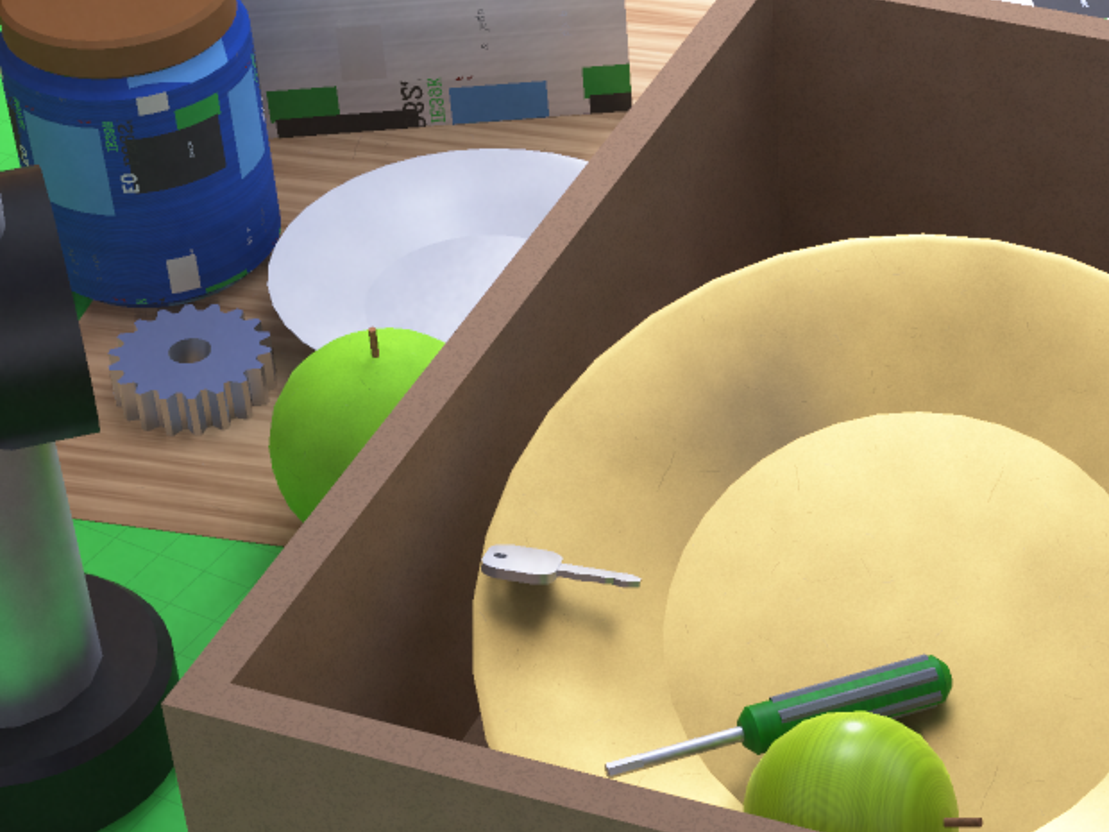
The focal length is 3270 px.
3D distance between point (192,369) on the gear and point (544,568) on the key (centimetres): 25
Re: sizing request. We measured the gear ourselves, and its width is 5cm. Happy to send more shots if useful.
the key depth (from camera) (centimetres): 85
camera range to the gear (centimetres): 103
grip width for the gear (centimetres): 5
